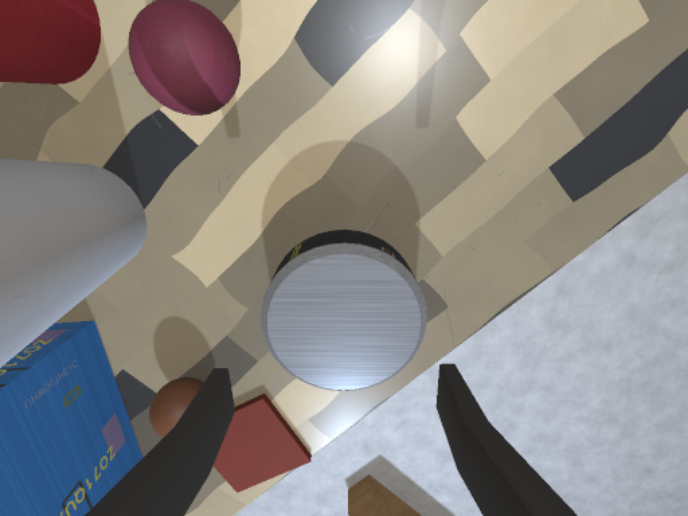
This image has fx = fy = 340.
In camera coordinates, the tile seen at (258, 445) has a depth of 9.2in.
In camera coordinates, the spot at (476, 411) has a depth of 4.3in.
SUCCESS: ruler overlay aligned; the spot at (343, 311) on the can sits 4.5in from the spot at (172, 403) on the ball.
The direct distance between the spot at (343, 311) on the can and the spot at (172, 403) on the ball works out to 4.5in.
